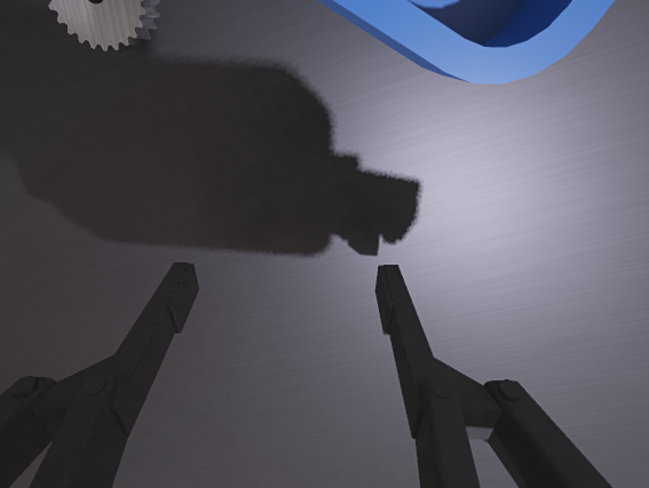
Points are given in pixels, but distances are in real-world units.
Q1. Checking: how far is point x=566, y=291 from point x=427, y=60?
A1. Approx. 11 centimeters

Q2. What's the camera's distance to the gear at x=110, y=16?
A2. Approx. 9.9 centimeters

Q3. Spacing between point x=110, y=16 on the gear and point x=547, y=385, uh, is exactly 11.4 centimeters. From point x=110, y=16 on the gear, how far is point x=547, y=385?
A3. 11.4 centimeters

